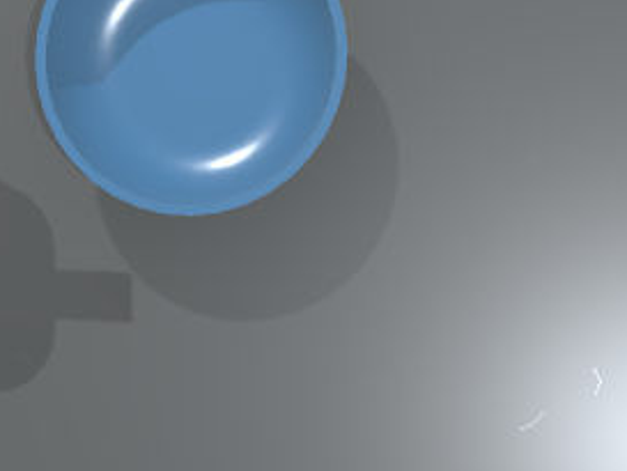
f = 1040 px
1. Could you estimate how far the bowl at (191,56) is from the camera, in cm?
Roughly 31.1 centimetres.
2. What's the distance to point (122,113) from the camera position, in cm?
31.1 centimetres from the camera.
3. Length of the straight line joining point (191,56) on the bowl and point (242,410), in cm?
Straight line: 10.7 centimetres.
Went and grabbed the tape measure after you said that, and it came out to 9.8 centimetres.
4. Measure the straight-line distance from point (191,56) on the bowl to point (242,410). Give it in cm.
I get 9.8 centimetres.
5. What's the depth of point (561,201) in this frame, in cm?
28.6 centimetres from the camera.
